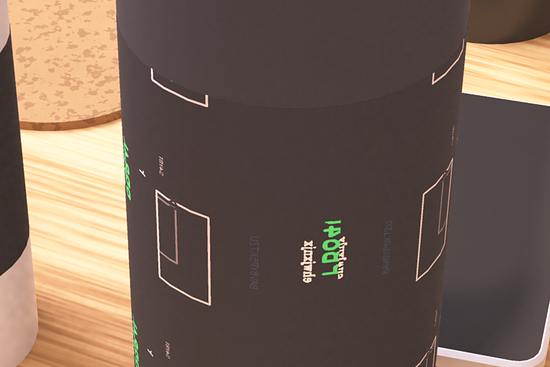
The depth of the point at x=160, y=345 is 46.3cm.
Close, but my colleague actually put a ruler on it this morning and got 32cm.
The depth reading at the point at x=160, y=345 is 32cm.
